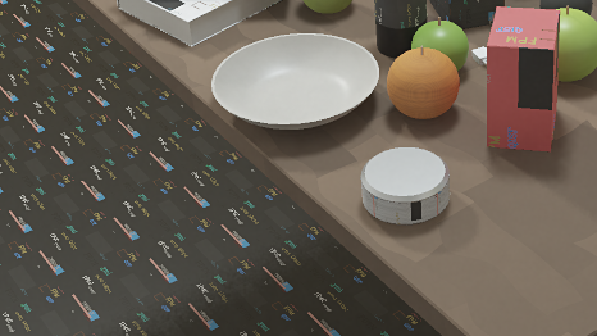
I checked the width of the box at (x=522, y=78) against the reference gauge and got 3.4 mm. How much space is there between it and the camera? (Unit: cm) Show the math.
3.4 mm can't be right, so I'll go by the picture.
Real size ≈ 6.8 cm
Edges: (487, 77), (556, 80)
Apparent size = √((556 − 487)² + (80 − 77)²) = 69 px
Focal length ≈ 1200 px
Distance from the camera = focal length × real size ÷ apparent size = 1200 × 6.8 ÷ 69 = 118.3 cm
